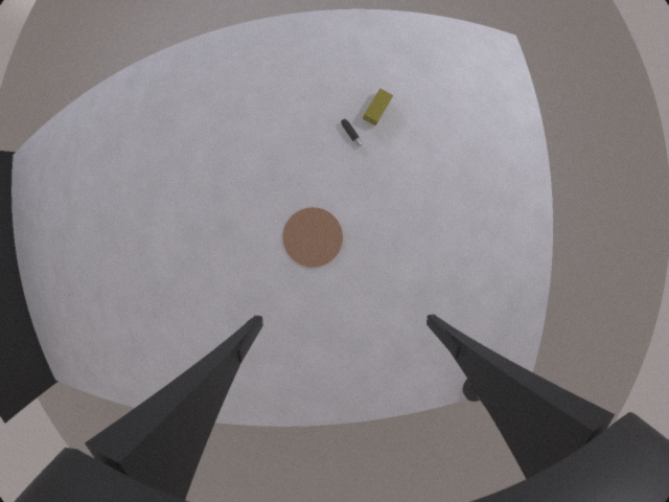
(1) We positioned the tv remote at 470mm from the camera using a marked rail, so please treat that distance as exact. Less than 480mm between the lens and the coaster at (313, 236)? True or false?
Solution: True.
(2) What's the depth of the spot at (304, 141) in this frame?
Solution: 393mm.
